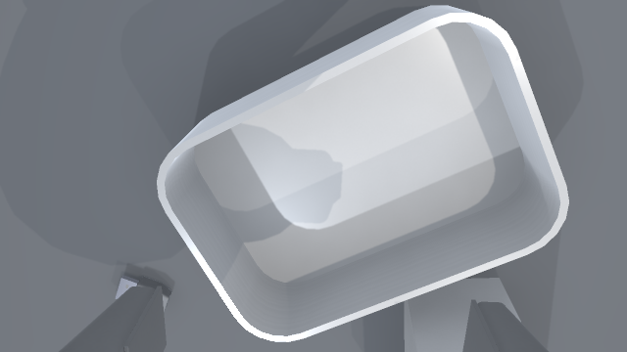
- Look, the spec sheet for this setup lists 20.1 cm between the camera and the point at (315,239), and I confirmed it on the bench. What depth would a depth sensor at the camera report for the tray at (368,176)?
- 19 cm
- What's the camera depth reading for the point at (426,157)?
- 18.6 cm
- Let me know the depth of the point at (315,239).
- 20.1 cm
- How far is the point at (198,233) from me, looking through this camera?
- 17.2 cm
